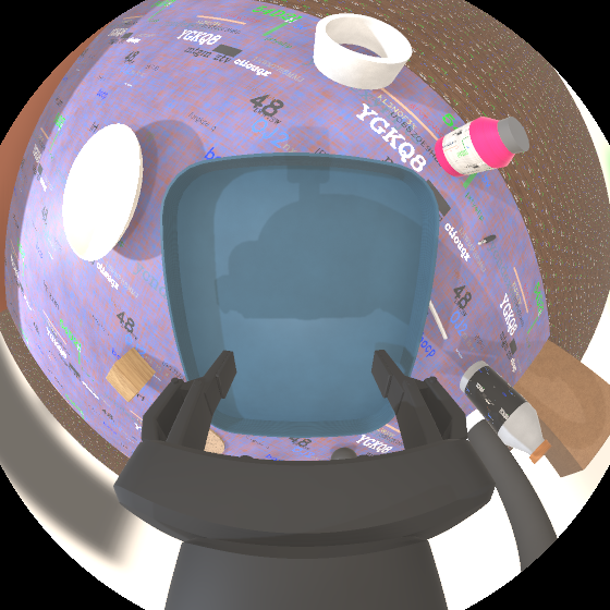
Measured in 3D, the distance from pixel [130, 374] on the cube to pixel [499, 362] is 550 mm.
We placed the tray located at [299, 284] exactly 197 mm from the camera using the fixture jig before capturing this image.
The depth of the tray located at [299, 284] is 197 mm.
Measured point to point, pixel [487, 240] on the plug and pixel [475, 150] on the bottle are 115 mm apart.
